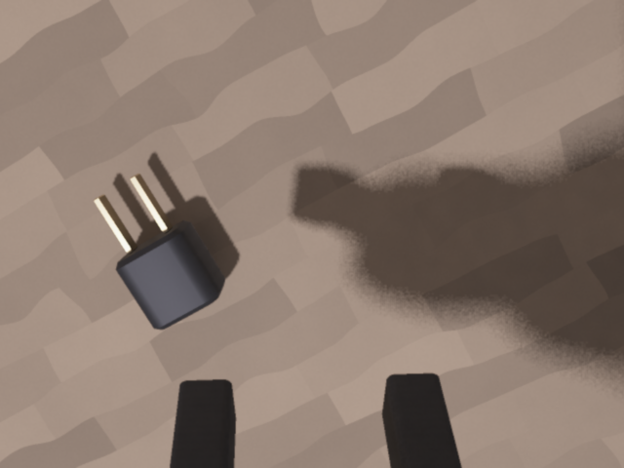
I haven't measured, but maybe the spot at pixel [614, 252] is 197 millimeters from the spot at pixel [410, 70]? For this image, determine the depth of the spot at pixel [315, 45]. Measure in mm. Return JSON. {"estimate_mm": 187}
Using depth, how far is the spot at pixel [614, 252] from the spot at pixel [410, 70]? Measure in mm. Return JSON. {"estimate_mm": 83}
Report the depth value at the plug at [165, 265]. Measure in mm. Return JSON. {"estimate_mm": 180}
